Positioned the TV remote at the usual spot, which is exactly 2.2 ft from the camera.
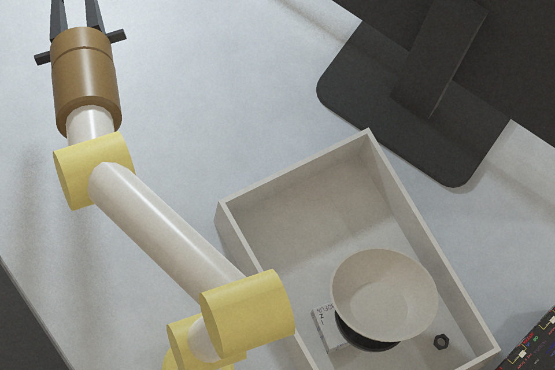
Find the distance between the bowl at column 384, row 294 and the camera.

6 ft

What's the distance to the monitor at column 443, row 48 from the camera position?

5.9 ft

